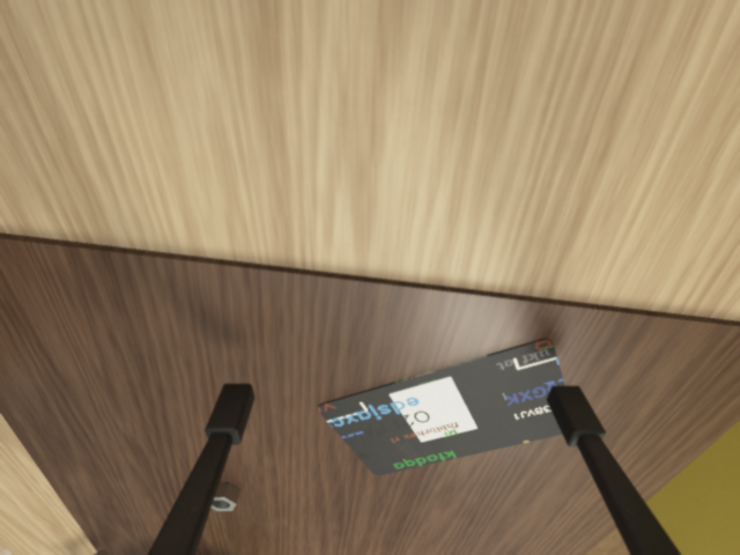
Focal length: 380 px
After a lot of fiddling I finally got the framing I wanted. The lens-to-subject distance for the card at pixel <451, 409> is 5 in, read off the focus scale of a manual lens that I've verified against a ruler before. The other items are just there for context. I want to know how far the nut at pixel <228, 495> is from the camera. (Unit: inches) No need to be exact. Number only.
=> 6
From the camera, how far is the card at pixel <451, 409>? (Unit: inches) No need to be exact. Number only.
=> 5
